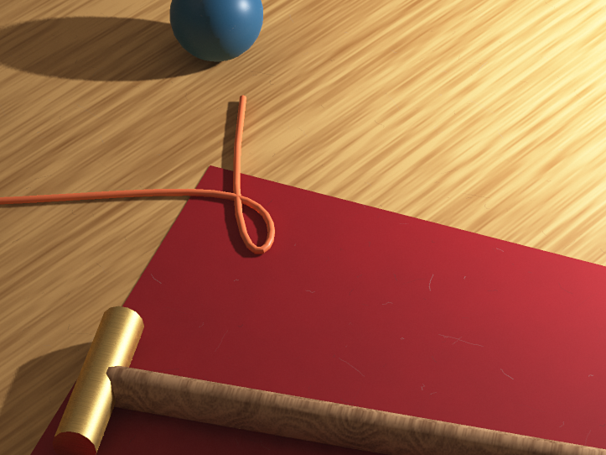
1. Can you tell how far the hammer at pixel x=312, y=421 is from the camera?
1.43m.
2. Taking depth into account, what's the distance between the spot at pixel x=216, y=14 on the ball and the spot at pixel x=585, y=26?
0.28m.
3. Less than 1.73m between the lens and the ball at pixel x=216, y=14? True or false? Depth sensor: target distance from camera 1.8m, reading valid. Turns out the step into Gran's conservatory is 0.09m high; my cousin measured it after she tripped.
False.
